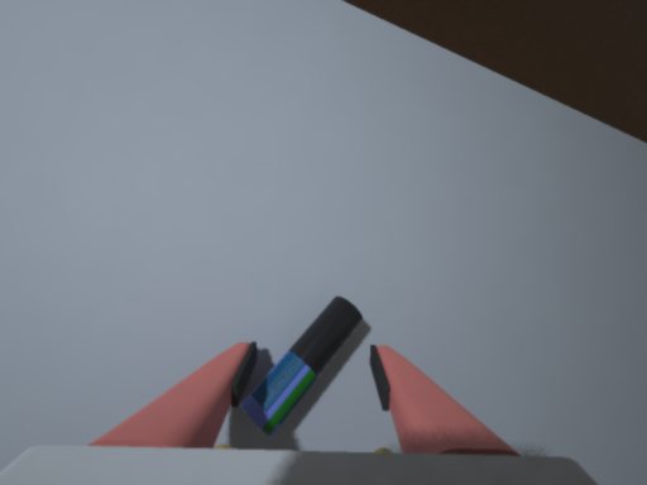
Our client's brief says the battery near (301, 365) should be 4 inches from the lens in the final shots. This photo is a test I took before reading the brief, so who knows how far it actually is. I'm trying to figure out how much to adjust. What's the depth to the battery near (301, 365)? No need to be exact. Approx. 5 inches
